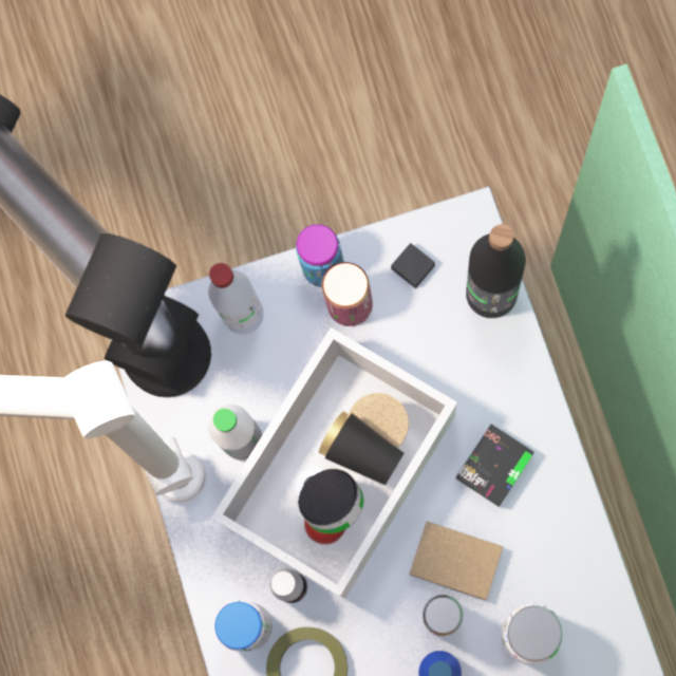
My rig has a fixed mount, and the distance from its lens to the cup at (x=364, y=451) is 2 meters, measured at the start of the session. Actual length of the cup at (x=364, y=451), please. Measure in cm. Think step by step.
Distance ≈ 200.0 cm (given)
Endpoints: (337, 435), (395, 469)
Size in pixels = √((395 − 337)² + (469 − 435)²) = 67 px
Focal length ≈ 1450 px
True size = distance × size in pixels ÷ focal length = 200.0 × 67 ÷ 1450 = 9.2 cm
